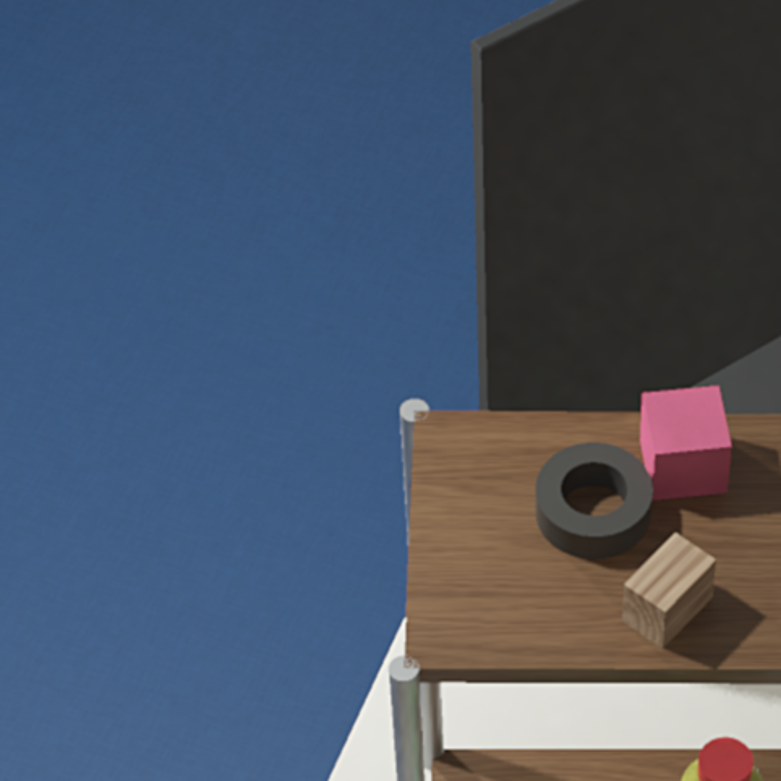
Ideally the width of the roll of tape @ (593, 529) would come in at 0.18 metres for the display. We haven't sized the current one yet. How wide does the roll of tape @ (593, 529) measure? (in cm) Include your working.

Depth ≈ 137.0 cm
Edge pixels: (535, 500), (652, 500)
Apparent size = 652 − 535 = 117 px
Focal length ≈ 2880 px
Real size = depth × apparent size / focal length = 137.0 × 117 / 2880 = 5.6 cm
